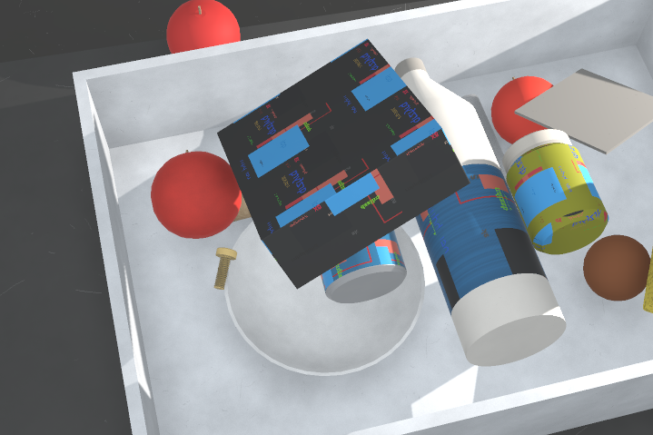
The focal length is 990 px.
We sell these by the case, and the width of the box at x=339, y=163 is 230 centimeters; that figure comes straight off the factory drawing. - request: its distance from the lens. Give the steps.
230 centimeters can't be right, so I'll go by the picture.
Real size ~ 15.7 cm
Endpoints: (250, 214), (424, 107)
Size in pixels = sqrt((424 - 250)**2 + (214 - 107)**2) = 204 px
Distance from the camera = focal length * real size / size in pixels = 990 * 15.7 / 204 = 76.2 cm
